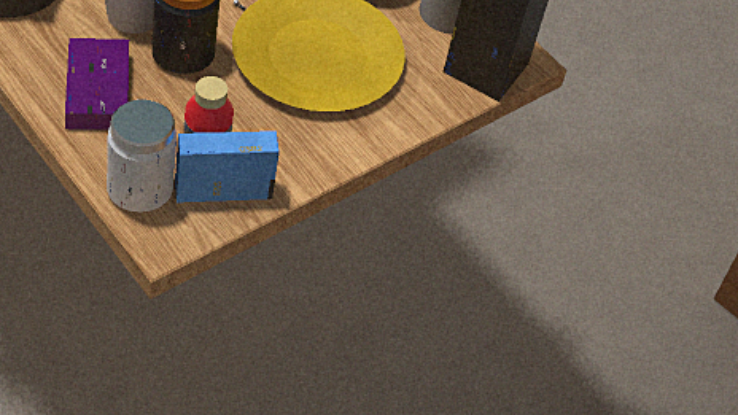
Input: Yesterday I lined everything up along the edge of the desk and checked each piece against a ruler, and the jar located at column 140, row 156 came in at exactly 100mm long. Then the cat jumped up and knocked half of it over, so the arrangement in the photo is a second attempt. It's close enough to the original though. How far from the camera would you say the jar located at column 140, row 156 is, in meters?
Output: 1.24 m
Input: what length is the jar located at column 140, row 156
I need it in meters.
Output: 0.1 m
